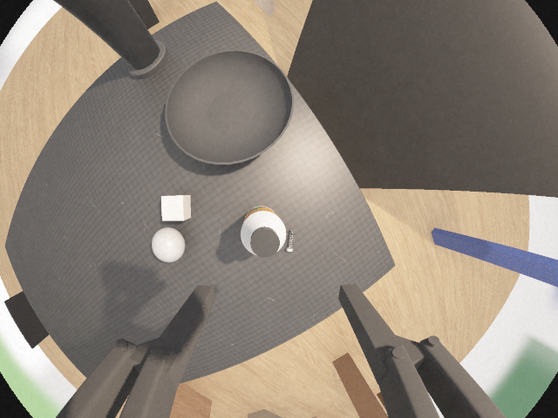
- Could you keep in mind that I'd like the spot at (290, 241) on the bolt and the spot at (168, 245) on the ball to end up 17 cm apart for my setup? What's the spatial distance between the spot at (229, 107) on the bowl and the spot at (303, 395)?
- 229.4 cm
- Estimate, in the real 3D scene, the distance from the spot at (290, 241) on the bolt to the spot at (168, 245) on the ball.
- 19.4 cm
